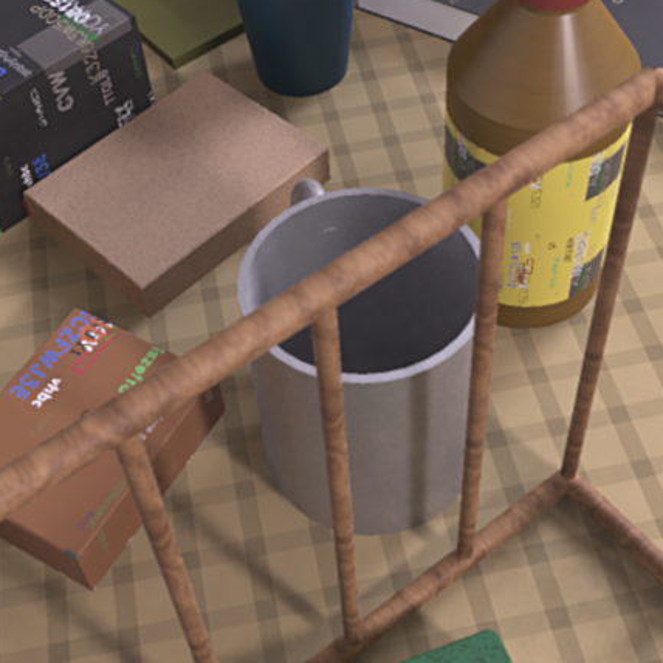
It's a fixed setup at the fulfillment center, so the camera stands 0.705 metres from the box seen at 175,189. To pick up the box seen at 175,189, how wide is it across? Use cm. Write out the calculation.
Distance = 70.5 cm (given)
Edges: (81, 259), (271, 113)
Span in the image = sqrt((271 - 81)^2 + (259 - 113)^2) = 240 px
Focal length: about 1140 px
Actual span = distance * span in the image / focal length = 70.5 * 240 / 1140 = 14.8 cm
